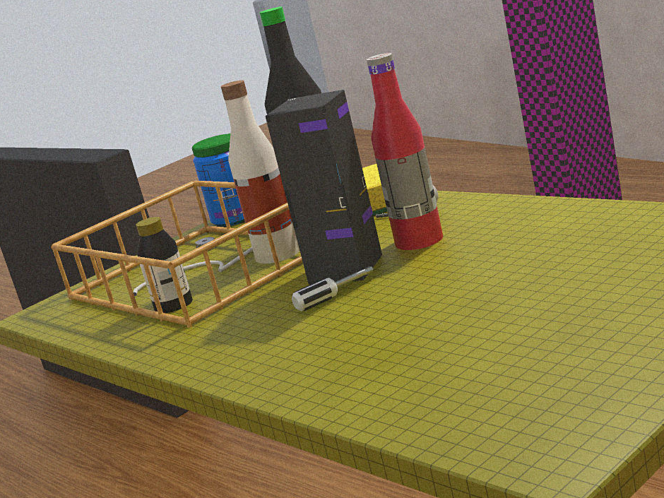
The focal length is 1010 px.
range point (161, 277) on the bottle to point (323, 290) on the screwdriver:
8 in
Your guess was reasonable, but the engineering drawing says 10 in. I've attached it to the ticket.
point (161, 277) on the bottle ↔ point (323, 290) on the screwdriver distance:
10 in
